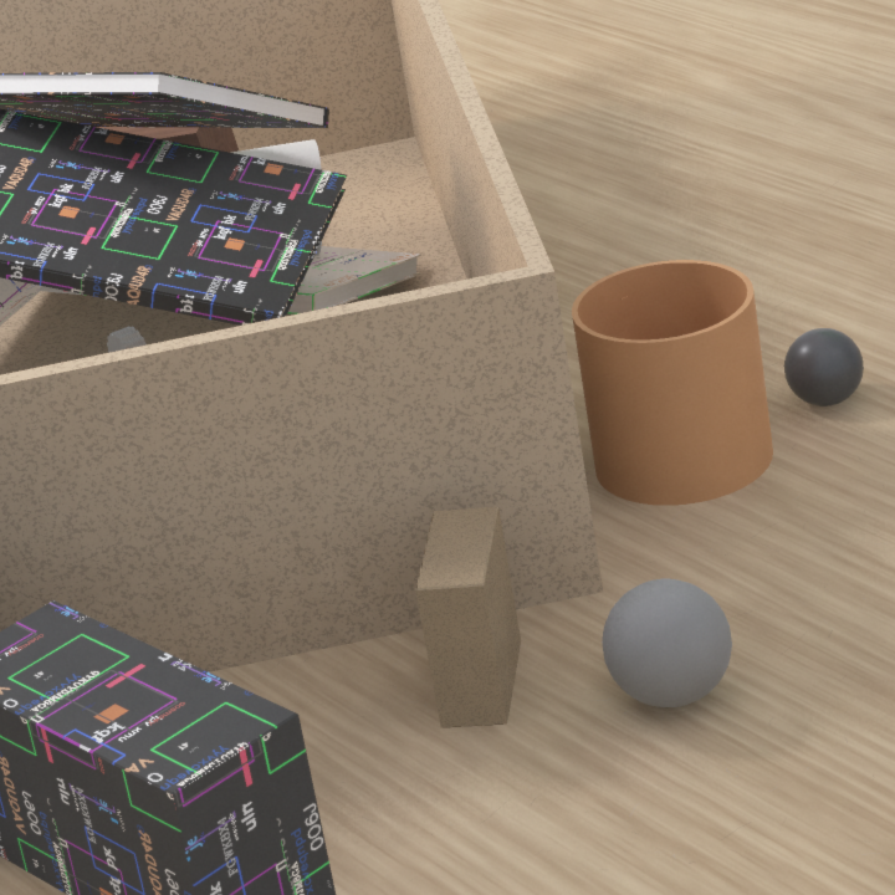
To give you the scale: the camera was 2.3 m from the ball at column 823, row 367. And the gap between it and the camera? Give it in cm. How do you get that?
Depth = 230.0 cm (your figure)
No estimate is needed, so the answer is 230.0 cm.
